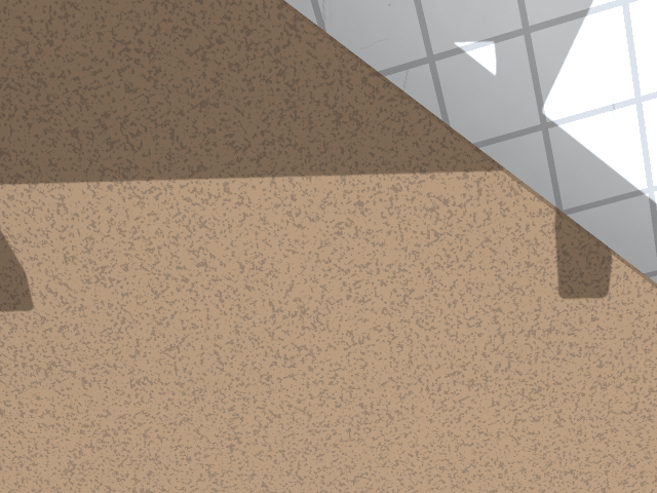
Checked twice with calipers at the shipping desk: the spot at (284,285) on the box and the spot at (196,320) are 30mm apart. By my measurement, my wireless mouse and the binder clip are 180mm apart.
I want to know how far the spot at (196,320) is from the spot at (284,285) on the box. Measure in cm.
3 cm

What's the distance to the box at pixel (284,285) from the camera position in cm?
16.9 cm

